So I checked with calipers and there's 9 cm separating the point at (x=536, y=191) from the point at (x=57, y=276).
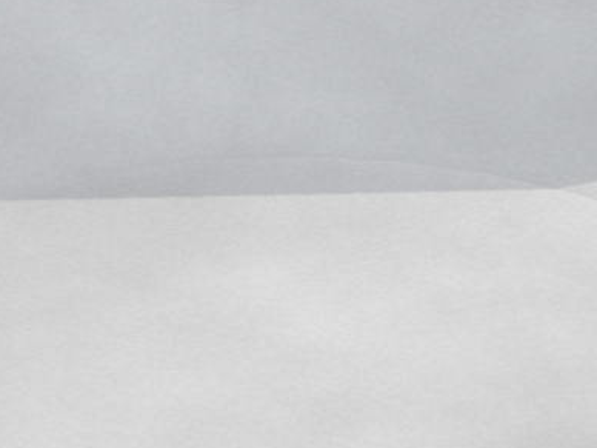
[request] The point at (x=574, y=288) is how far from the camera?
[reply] 68.4 cm.
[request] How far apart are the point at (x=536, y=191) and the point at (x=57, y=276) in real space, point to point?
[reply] 9 cm.
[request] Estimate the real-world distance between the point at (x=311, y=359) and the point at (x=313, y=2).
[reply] 11.2 cm.
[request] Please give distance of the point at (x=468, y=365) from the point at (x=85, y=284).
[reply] 7.1 cm.
